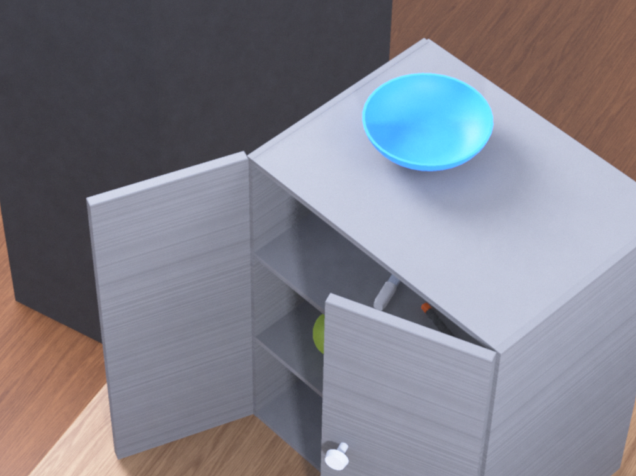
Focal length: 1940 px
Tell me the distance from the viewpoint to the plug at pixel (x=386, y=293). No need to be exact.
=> approximately 2.3 m
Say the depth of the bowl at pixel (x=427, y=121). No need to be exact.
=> approximately 2.3 m
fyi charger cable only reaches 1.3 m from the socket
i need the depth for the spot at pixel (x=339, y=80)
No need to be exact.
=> approximately 3.8 m
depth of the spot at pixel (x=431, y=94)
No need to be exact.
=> approximately 2.3 m
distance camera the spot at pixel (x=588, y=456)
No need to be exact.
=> approximately 2.4 m
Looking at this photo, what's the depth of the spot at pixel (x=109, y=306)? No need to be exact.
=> approximately 2.3 m
